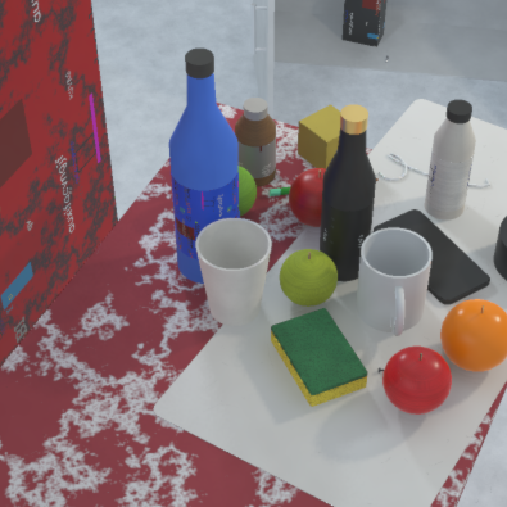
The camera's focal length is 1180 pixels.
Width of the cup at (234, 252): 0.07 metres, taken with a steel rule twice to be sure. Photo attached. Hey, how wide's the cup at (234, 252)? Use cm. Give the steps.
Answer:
True span = 7.0 cm, as given
So the width is 7.0 cm.
